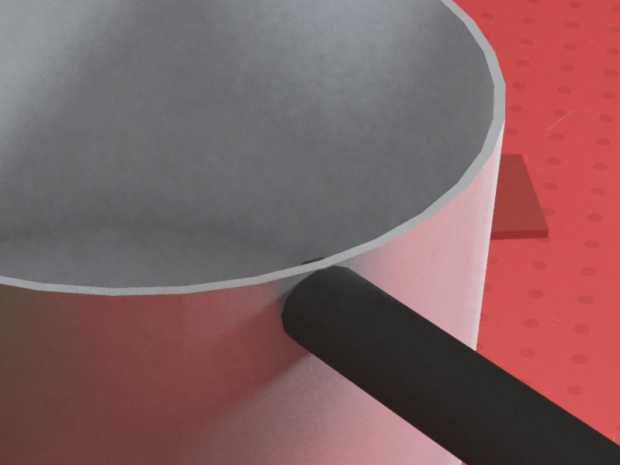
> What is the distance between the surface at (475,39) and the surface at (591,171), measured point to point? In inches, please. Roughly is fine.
Around 7 in
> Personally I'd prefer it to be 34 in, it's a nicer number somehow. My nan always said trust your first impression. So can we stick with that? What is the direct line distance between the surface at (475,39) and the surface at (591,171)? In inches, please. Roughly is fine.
Around 7 in
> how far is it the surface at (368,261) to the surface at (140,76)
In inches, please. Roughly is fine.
Around 8 in
